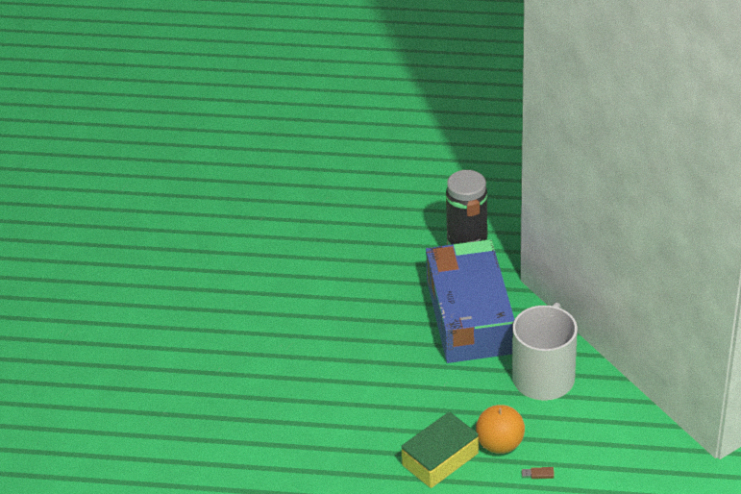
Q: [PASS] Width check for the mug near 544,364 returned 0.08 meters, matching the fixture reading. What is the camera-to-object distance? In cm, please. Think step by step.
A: Physical size = 8.0 cm, as given
Endpoints: (514, 350), (575, 351)
Size in the image = √((575 − 514)² + (351 − 350)²) = 61 px
Focal length ≈ 1710 px
Distance from the camera = focal length × physical size ÷ size in the image = 1710 × 8.0 ÷ 61 = 224.3 cm
